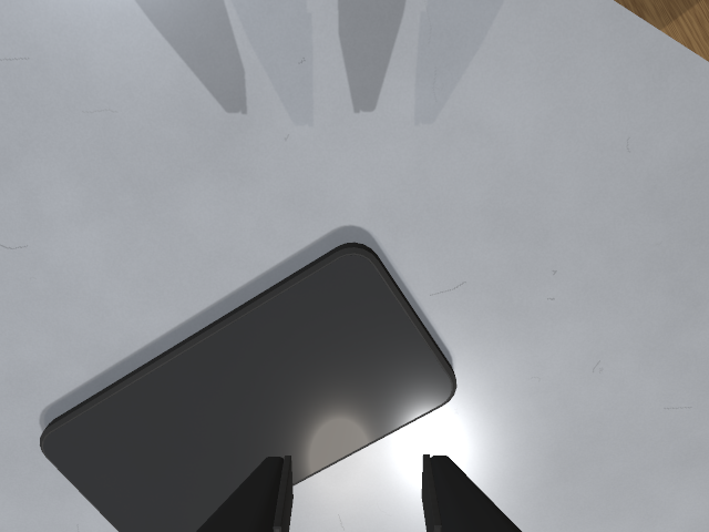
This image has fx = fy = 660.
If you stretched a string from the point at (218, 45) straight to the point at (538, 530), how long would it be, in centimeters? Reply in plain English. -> Looks like 21.6 cm.
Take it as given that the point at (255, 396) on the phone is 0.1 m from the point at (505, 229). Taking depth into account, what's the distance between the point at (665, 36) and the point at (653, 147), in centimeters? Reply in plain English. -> Straight line: 3.2 cm.
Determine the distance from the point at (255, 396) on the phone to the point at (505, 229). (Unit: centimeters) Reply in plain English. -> I get 10 cm.
